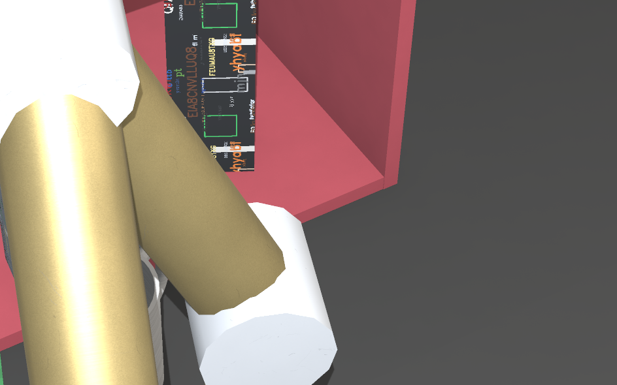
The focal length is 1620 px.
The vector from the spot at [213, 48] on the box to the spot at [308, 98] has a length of 0.165 metres.
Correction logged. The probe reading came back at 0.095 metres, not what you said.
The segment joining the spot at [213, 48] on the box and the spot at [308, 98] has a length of 0.095 metres.
